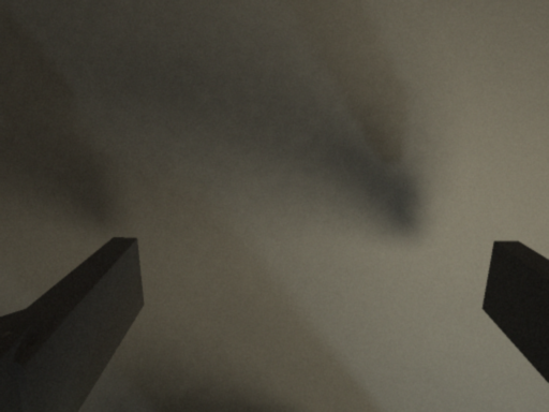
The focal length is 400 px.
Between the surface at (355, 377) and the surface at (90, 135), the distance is 124 millimeters.
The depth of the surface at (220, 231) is 134 millimeters.
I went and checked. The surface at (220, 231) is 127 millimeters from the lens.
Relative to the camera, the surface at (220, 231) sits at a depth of 127 millimeters.
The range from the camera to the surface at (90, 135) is 119 millimeters.
